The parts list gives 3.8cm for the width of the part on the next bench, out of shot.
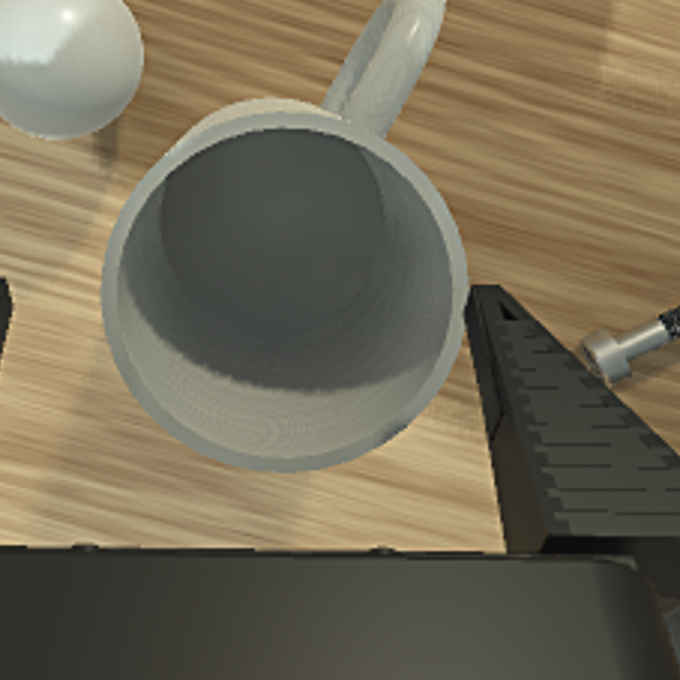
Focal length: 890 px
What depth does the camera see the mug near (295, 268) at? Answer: 25.1cm.
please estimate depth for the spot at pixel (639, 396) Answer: 27.7cm.
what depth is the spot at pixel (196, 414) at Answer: 18.1cm.
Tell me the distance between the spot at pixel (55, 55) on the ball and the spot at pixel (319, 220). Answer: 8.7cm.
